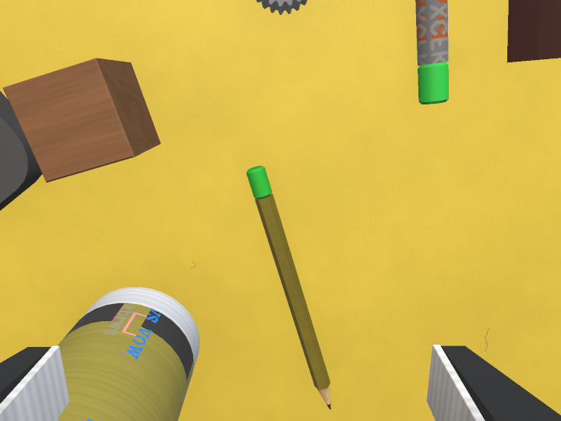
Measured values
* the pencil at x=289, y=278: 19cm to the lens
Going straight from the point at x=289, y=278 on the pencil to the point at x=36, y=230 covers 11.9cm.
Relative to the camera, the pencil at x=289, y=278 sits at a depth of 19cm.
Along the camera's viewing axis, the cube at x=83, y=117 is 14.3cm out.
